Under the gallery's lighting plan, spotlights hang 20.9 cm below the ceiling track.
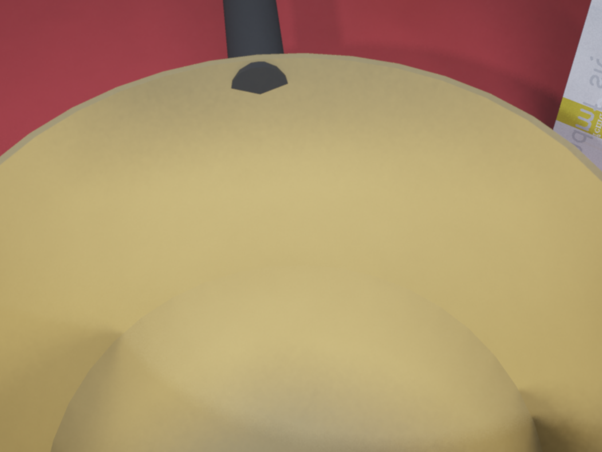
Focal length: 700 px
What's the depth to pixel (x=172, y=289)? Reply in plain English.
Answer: The depth of pixel (x=172, y=289) is 31.8 cm.
